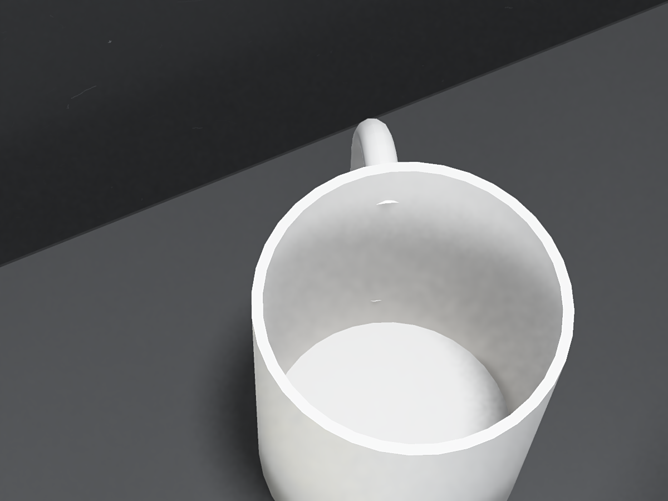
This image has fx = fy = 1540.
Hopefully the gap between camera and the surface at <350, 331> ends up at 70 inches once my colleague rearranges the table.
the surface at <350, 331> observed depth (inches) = 21
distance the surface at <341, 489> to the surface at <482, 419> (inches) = 4
